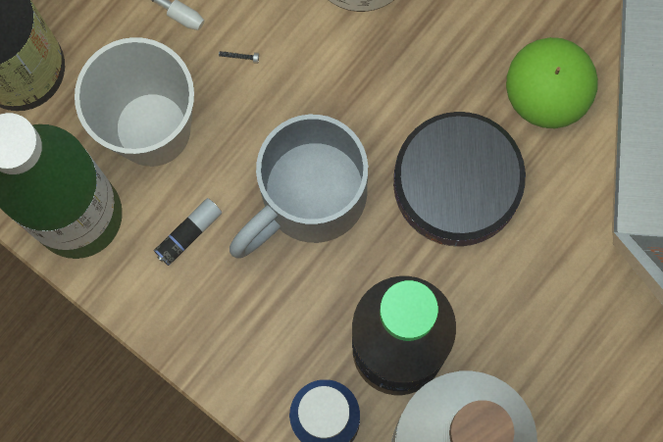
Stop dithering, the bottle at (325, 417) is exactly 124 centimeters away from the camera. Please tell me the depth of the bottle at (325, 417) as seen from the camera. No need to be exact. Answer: 124 centimeters.
